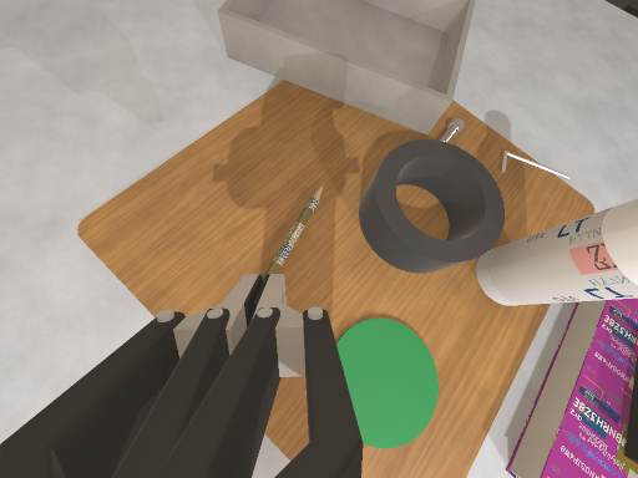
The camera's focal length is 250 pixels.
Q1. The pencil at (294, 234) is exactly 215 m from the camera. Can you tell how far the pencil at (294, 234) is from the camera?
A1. That 215 m doesn't fit this picture. I'd estimate 215 mm.

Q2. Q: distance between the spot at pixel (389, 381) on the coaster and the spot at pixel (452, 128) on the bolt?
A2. 263 mm

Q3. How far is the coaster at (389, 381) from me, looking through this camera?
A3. 192 mm

